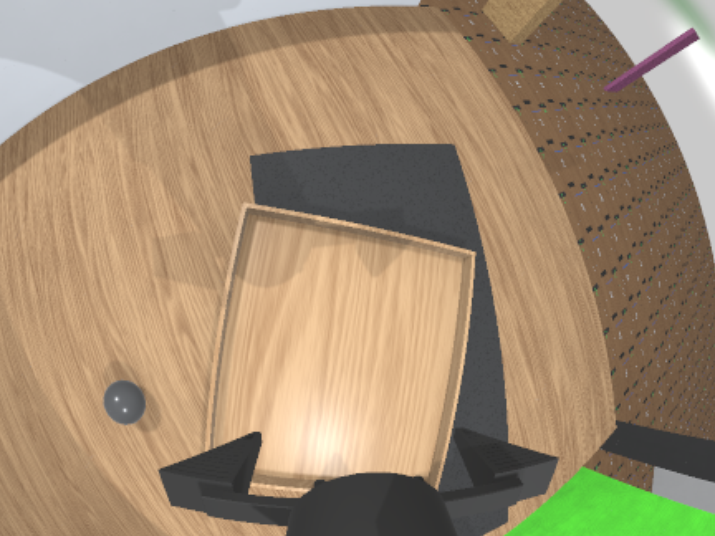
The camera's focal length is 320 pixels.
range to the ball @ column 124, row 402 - 204 millimeters.
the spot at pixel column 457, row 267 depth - 335 millimeters.
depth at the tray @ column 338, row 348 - 292 millimeters.
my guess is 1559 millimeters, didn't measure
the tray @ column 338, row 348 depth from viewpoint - 292 millimeters.
